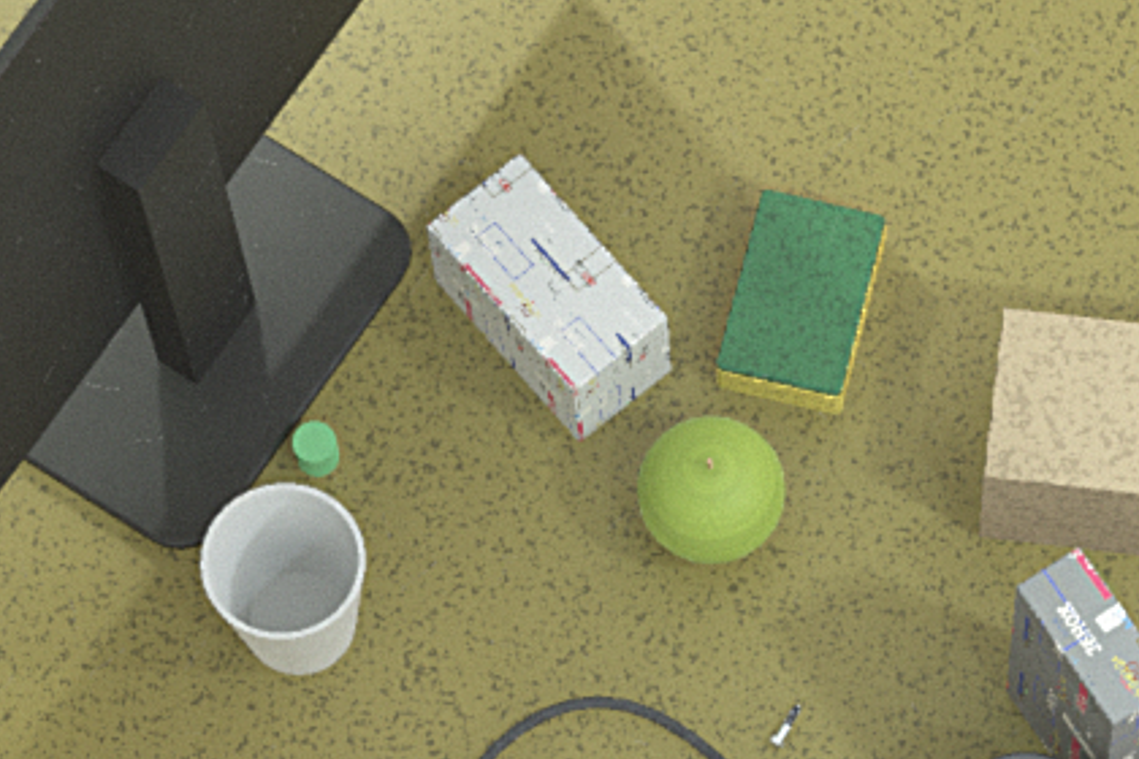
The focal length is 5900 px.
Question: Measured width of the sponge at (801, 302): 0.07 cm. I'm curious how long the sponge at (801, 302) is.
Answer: I make the sponge at (801, 302) about 0.11 m.

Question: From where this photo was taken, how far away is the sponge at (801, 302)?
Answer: Close to 3.1 m.

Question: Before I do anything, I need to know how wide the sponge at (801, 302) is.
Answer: About 0.07 m, going by the photo. Is 0.07 cm a typo?

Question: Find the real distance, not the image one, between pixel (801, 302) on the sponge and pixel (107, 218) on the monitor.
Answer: Approximately 0.39 m.

